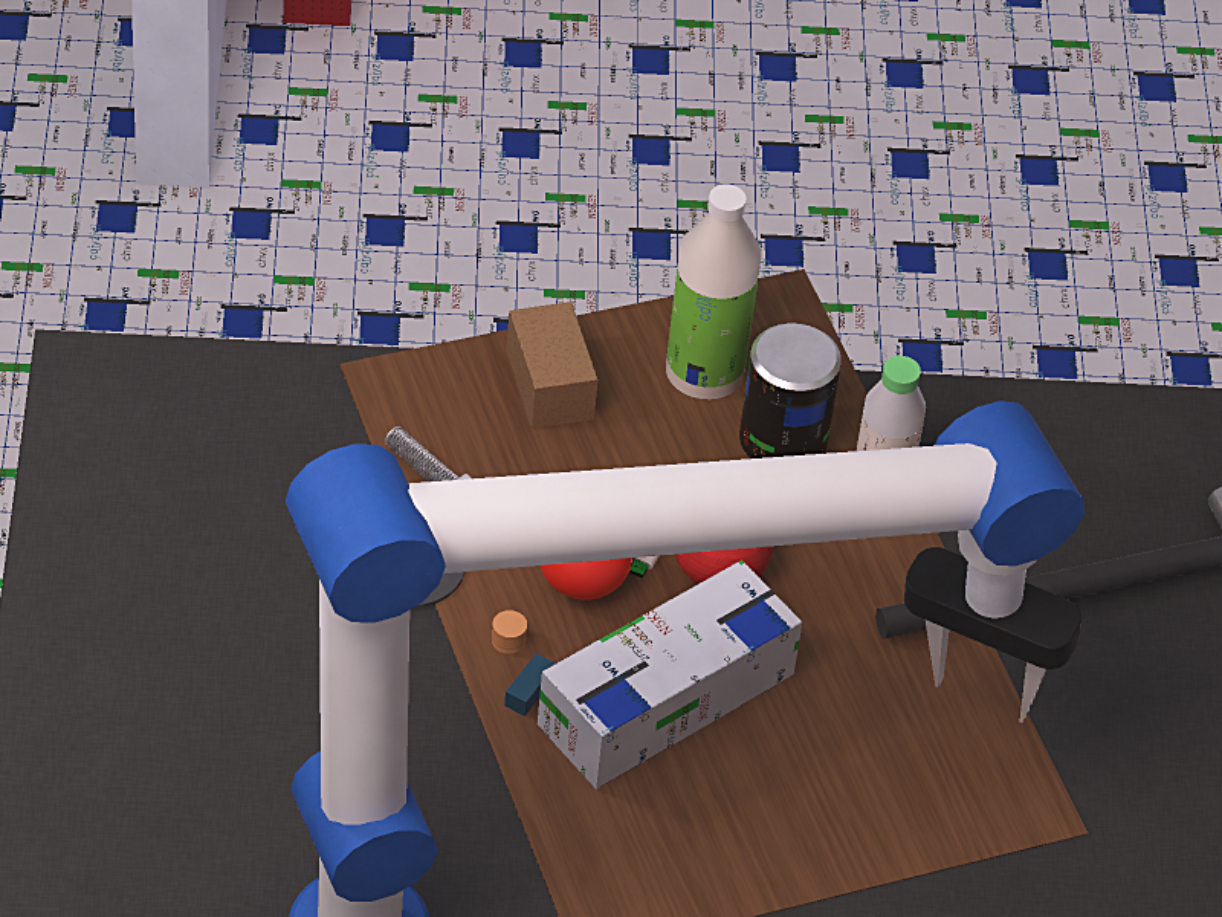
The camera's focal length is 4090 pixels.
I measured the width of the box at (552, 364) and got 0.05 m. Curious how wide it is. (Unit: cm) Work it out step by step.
Real size ≈ 5.0 cm (given)
So the width is 5.0 cm.
